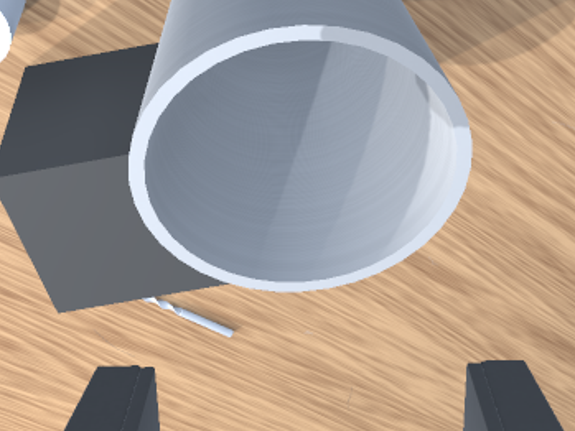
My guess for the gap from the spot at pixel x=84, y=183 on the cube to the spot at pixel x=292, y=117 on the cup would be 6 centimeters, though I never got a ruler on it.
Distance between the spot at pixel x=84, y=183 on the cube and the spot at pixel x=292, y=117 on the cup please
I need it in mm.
59 millimetres

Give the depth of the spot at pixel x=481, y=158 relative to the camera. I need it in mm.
309 millimetres

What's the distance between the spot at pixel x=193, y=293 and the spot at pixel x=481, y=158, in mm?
124 millimetres

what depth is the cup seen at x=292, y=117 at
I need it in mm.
223 millimetres

